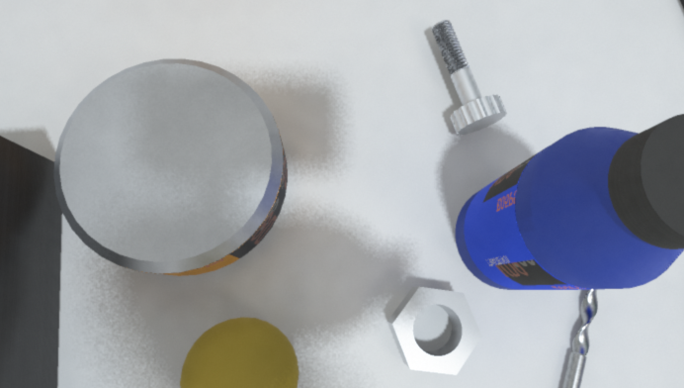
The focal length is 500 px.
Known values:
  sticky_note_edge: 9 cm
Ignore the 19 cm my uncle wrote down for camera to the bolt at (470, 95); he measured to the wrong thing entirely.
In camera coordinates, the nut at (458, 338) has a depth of 20 cm.
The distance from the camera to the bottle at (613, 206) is 12 cm.
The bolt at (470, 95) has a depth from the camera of 22 cm.
